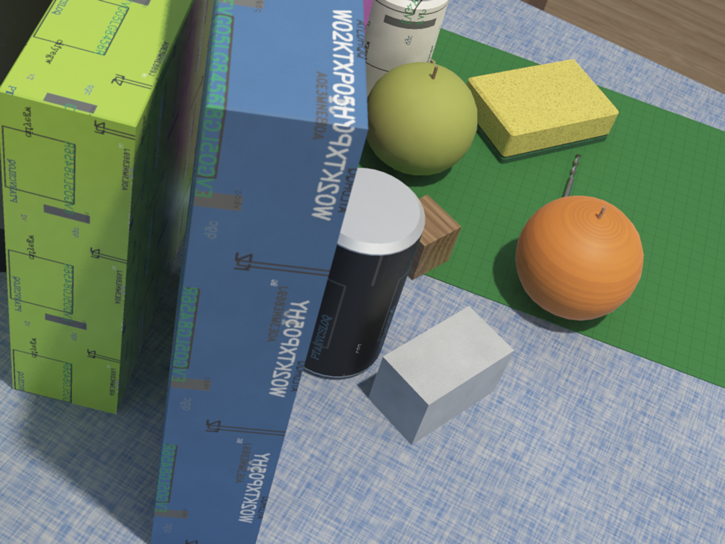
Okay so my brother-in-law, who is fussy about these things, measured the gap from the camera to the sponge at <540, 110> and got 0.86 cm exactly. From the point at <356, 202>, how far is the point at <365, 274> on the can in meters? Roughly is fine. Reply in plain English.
~0.04m
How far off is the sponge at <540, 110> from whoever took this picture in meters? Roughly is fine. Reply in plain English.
0.86 cm can't be right. It looks like about 0.86m.
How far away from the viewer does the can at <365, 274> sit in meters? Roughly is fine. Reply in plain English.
Depth: 0.62m.
